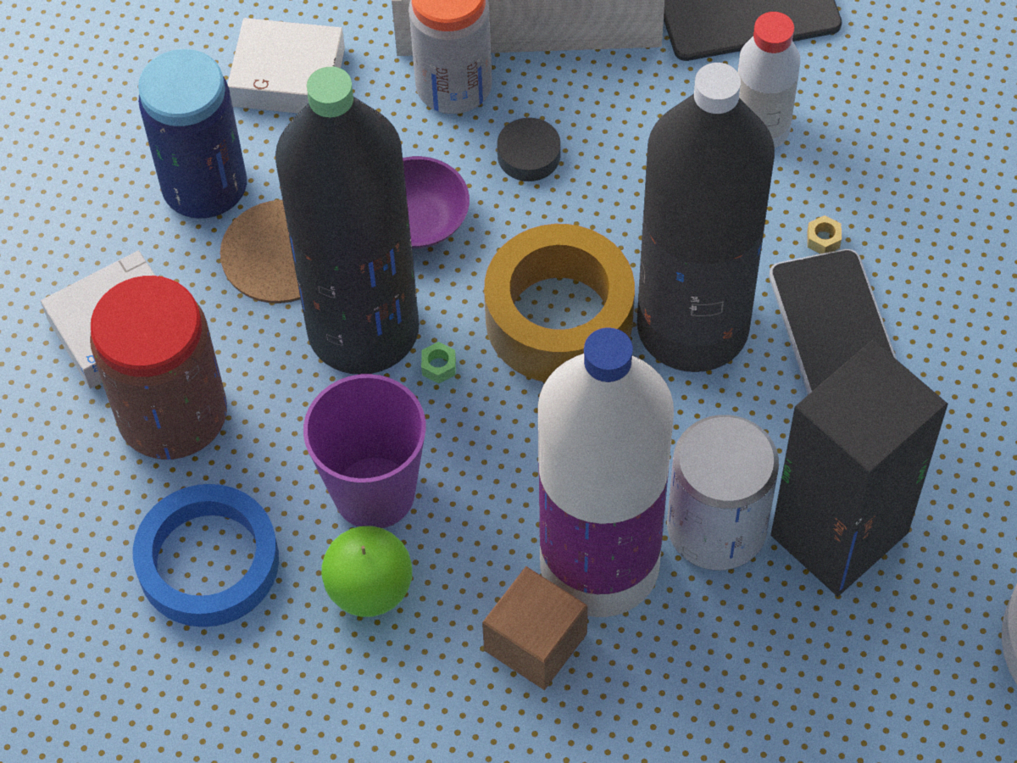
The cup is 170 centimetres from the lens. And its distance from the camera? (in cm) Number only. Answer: 170
